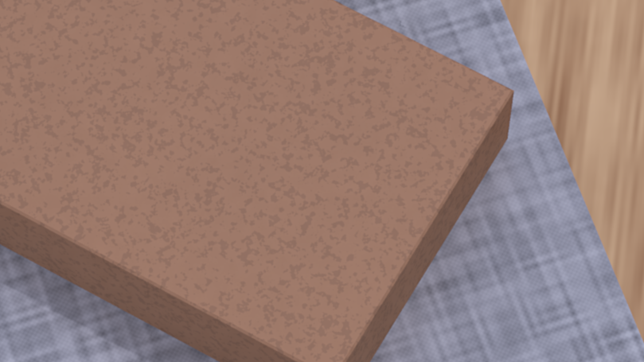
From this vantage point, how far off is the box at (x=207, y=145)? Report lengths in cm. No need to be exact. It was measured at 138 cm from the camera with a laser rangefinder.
138 cm.
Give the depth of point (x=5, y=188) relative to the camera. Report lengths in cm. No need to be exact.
Around 137 cm.
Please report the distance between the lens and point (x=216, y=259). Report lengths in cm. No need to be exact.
Around 135 cm.
